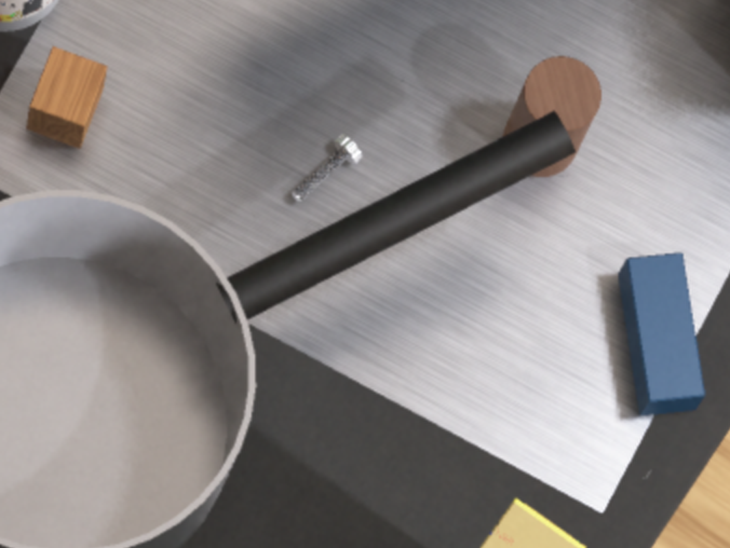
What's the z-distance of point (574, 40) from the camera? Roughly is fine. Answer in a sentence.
I'd say 2.4 m.

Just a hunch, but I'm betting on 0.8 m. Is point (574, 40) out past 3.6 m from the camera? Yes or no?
No

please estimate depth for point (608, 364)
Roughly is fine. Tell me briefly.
Looks like 2.4 m.

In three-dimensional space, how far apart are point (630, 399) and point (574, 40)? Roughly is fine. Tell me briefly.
Around 0.2 m, point to point.

